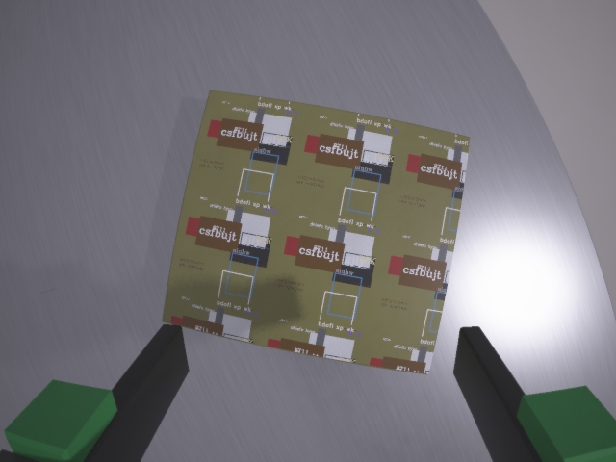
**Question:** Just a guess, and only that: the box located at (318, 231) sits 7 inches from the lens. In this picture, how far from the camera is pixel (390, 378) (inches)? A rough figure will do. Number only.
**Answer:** 9

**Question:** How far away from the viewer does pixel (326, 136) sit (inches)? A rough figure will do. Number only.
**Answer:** 8

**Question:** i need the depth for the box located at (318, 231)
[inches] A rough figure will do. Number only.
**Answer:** 8

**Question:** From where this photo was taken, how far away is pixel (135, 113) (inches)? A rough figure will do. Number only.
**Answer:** 10

